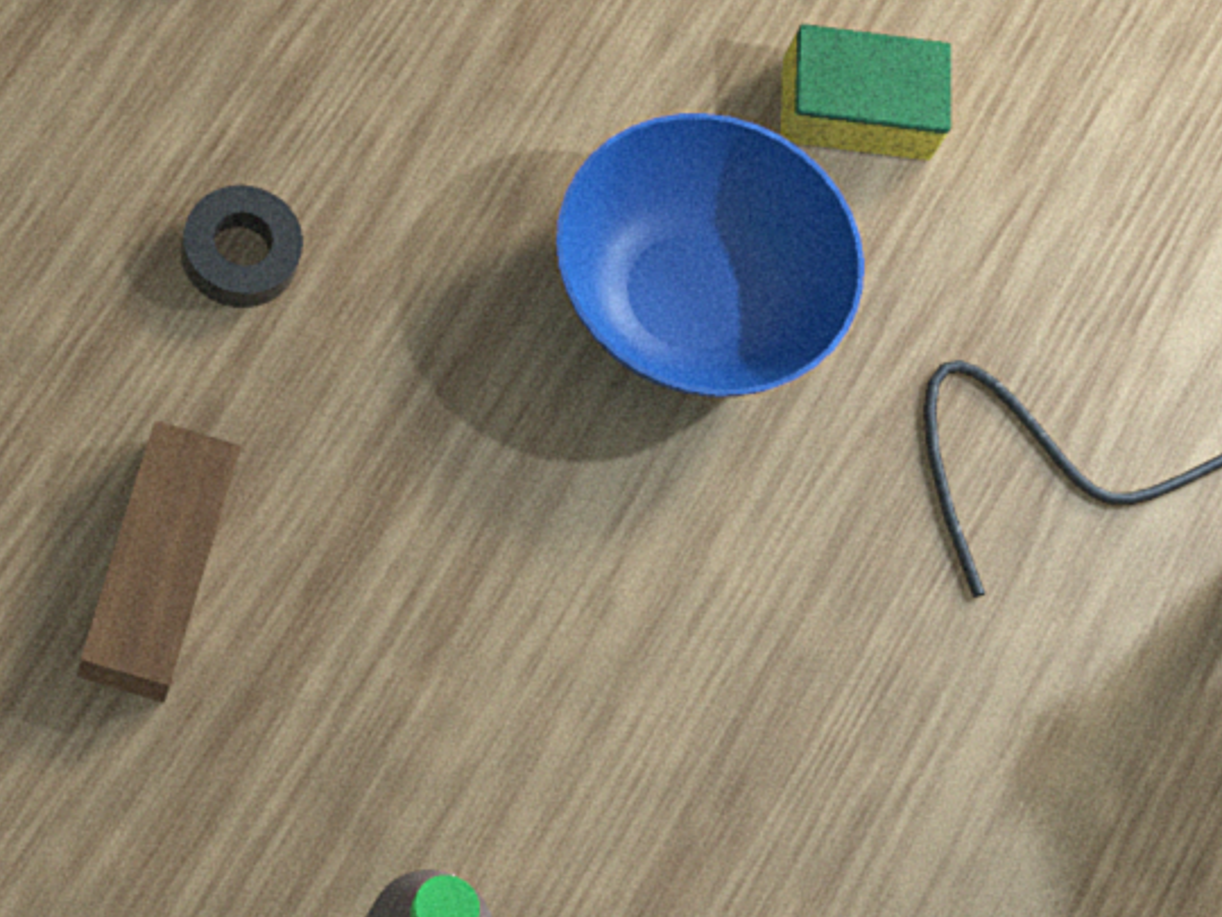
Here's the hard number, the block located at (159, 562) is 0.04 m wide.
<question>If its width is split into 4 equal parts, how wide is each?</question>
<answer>0.01 m.</answer>
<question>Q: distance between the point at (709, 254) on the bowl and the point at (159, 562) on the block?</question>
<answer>About 0.32 m.</answer>
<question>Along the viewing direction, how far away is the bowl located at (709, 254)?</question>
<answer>About 1.67 m.</answer>
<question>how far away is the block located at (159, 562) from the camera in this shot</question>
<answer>About 1.56 m.</answer>
